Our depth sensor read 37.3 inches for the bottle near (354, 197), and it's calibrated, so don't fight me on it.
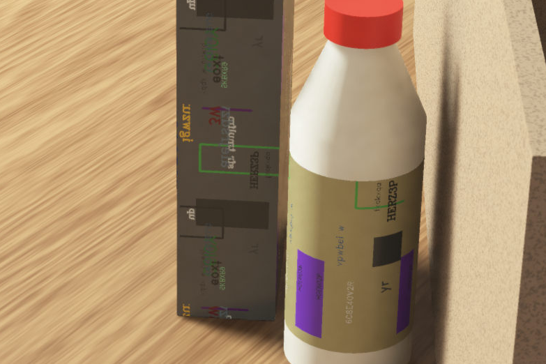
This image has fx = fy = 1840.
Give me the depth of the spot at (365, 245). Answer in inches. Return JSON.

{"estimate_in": 37.8}

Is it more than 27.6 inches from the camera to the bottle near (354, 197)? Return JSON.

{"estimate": true}

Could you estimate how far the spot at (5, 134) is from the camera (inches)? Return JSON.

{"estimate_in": 49.7}

